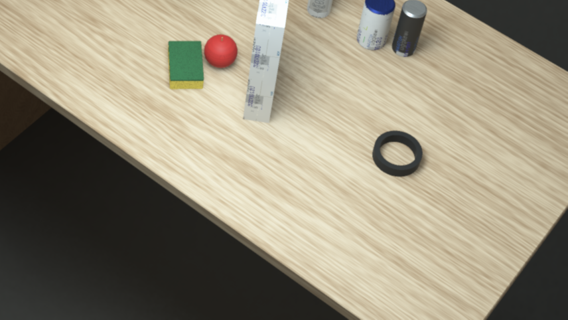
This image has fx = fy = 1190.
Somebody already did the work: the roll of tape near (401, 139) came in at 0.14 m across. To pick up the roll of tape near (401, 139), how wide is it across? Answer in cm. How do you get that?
Real size = 14.0 cm (your figure)
No estimate is needed, so the answer is 14.0 cm.
